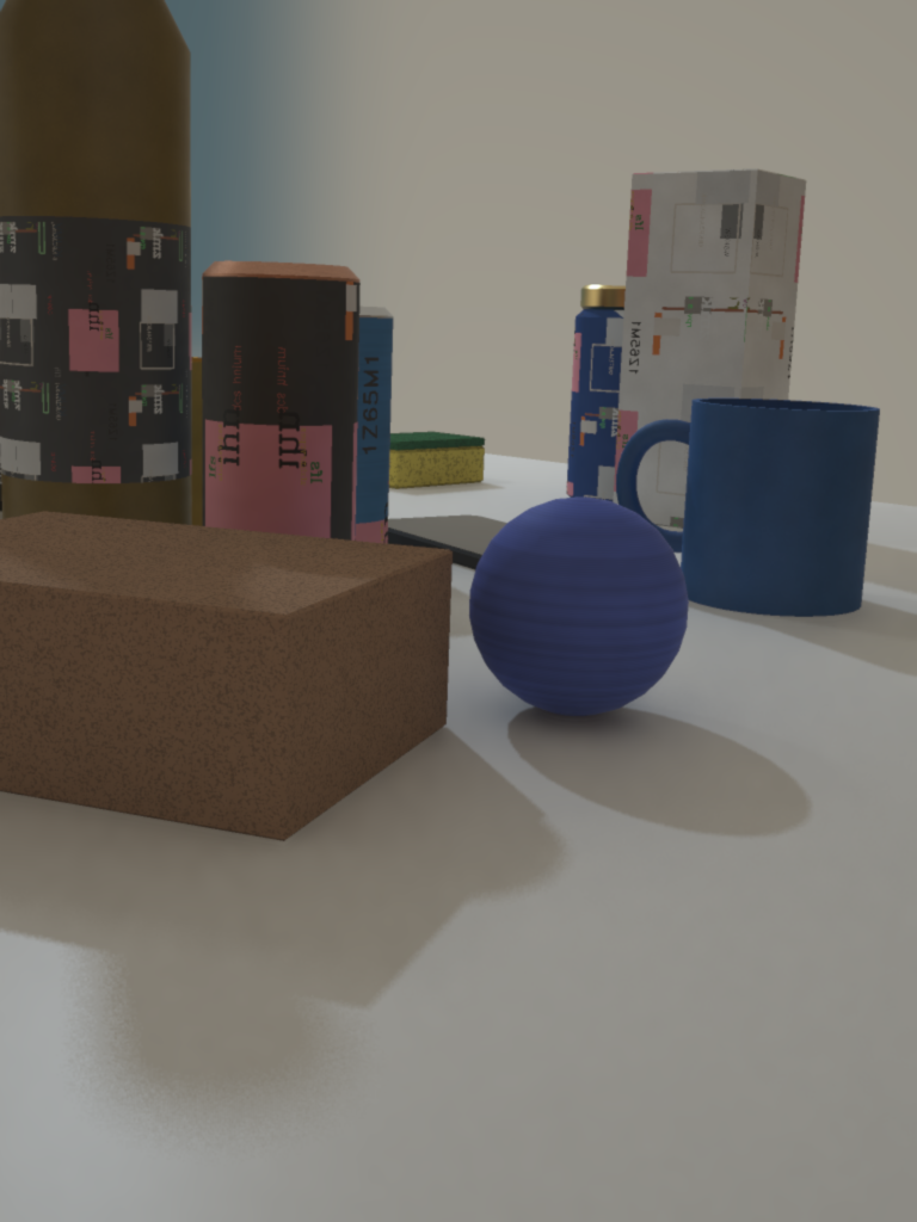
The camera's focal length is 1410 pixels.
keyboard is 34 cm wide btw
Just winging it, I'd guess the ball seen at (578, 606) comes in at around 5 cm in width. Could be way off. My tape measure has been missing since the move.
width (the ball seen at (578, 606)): 6 cm
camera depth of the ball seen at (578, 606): 40 cm
